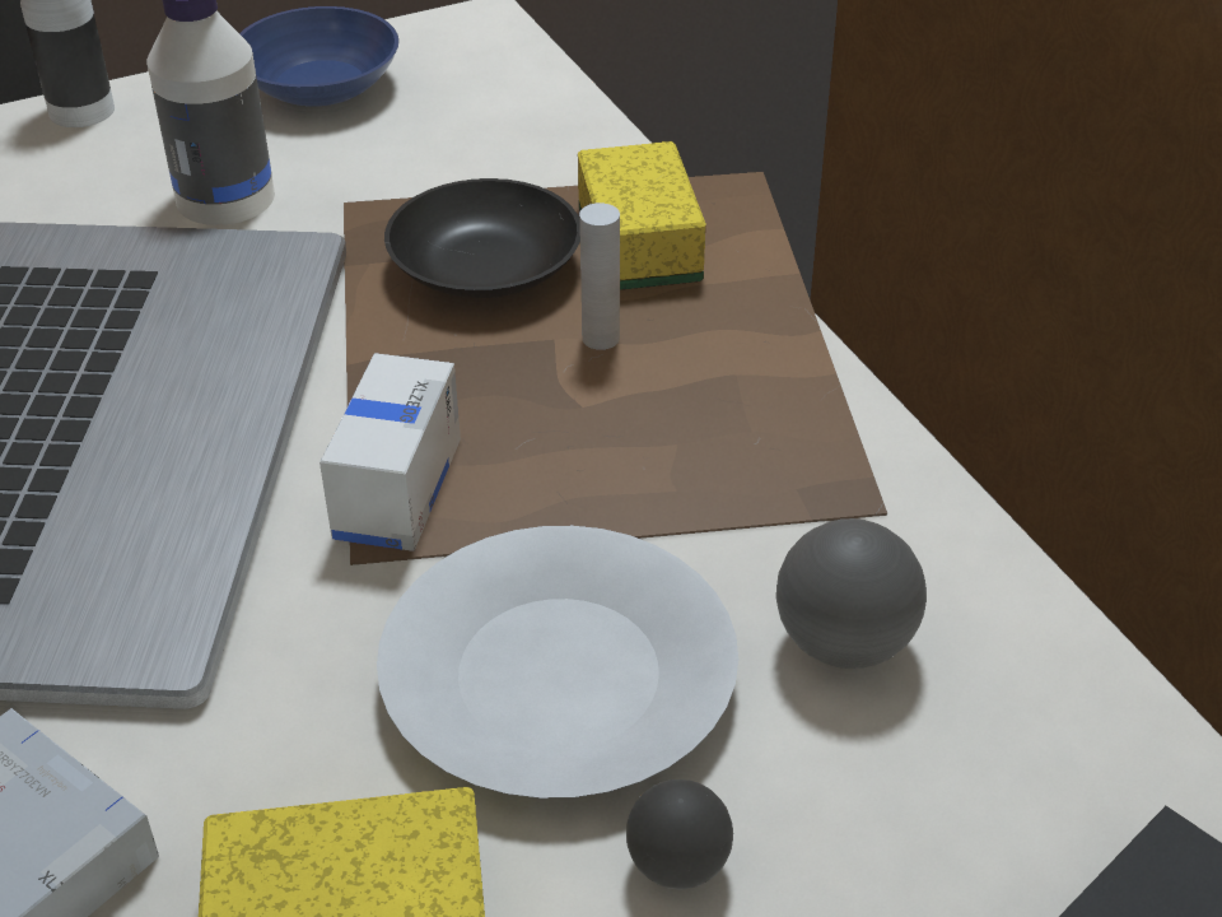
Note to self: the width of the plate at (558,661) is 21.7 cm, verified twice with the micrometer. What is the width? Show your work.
Actual span = 21.7 cm (your figure)
There's nothing to calculate: the width is 21.7 cm.
